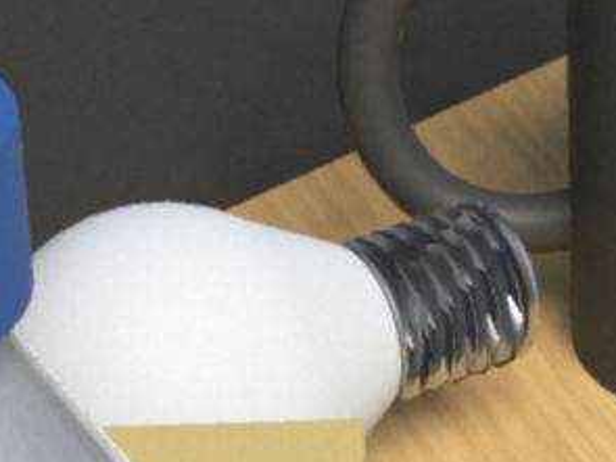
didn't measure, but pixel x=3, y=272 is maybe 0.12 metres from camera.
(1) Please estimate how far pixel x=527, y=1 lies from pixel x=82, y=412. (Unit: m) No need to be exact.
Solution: 0.4
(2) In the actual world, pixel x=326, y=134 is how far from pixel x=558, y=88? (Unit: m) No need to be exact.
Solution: 0.05
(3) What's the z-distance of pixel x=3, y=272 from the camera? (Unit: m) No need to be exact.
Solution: 0.22
